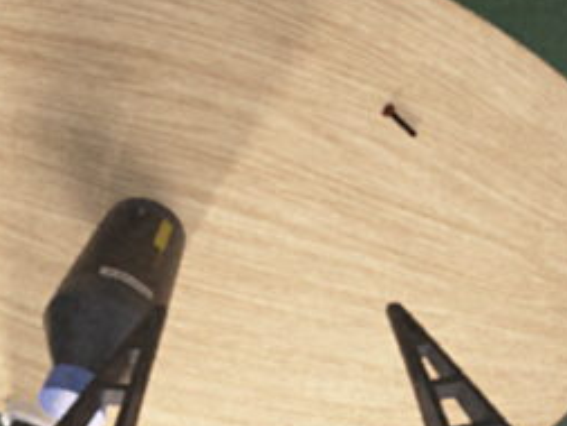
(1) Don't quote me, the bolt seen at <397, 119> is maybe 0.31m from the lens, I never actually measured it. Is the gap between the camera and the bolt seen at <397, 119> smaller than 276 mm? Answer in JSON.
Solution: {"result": true}
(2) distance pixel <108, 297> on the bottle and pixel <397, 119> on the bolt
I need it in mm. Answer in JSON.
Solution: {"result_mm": 184}
